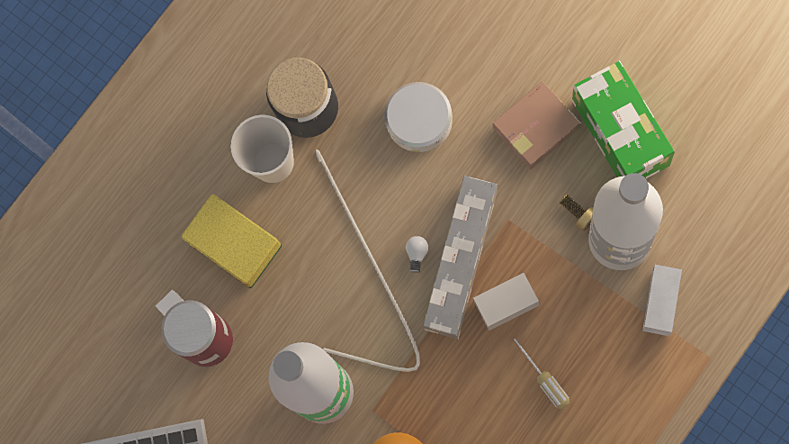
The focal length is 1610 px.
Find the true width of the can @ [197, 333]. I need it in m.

0.06 metres

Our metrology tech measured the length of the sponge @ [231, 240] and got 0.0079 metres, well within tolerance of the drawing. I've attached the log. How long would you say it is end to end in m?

About 0.11 metres, going by the photo. Is 0.0079 metres a typo?

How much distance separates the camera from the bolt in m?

1.98 metres

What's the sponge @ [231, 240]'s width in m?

0.07 metres

